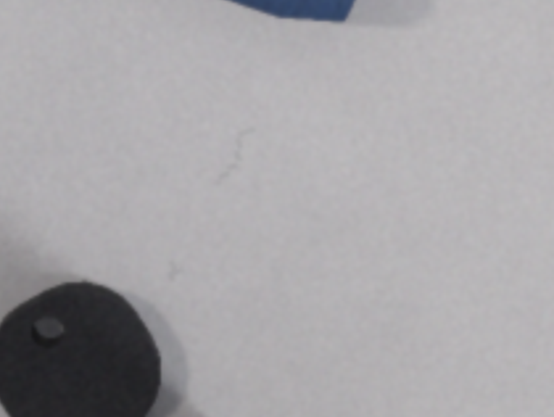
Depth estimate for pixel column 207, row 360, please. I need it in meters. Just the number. 0.162
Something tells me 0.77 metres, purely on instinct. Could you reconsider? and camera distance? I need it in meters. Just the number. 0.162
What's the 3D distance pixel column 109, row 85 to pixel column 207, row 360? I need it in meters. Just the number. 0.037
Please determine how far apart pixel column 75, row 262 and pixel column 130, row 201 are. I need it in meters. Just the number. 0.01
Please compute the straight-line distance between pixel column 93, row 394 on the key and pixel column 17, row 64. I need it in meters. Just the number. 0.042
